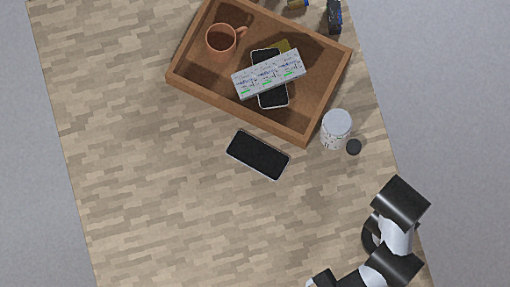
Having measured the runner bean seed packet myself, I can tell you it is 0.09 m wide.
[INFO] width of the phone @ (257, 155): 0.07 m
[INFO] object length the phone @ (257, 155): 0.15 m
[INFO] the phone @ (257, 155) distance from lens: 4.01 m
